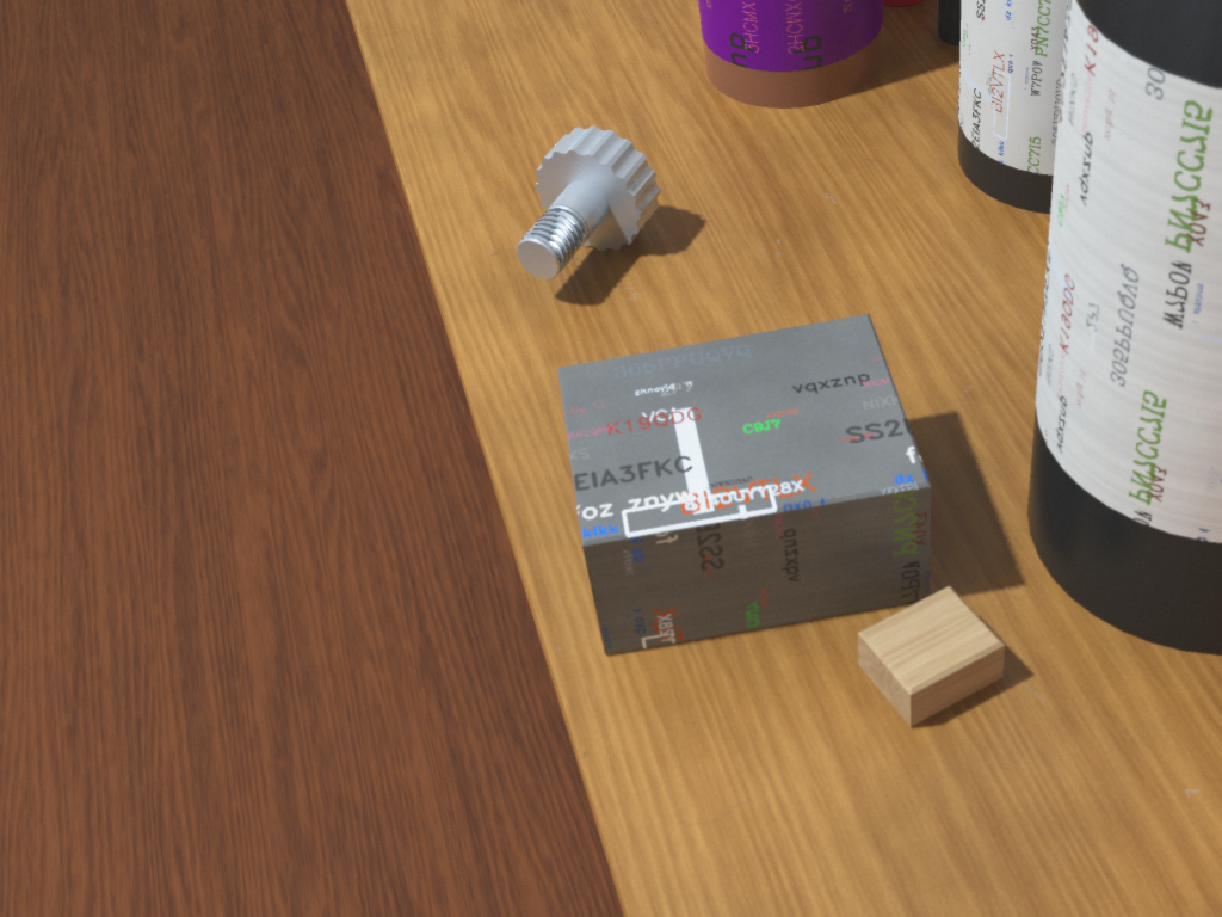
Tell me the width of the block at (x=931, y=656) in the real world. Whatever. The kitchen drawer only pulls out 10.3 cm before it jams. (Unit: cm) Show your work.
Depth ~ 38.8 cm
Edge pixels: (875, 684), (986, 624)
Span in the image = sqrt((986 - 875)**2 + (684 - 624)**2) = 126 px
Focal length ~ 1630 px
Real span = depth * span in the image / focal length = 38.8 * 126 / 1630 = 3.0 cm
